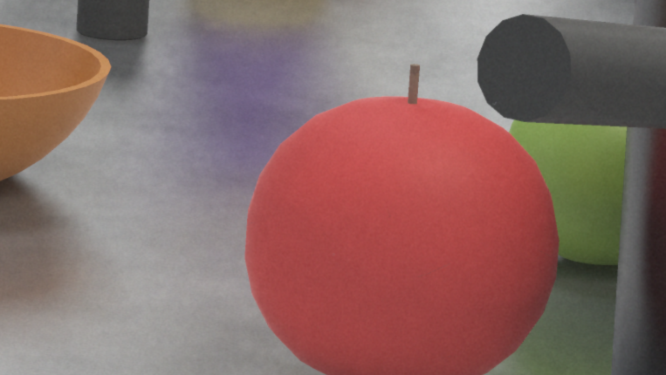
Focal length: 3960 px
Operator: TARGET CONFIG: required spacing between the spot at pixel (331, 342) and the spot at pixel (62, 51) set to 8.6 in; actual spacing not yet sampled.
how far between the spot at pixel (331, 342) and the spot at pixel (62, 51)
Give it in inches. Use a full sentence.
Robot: Measured point to point, the spot at pixel (331, 342) and the spot at pixel (62, 51) are 10.6 in apart.
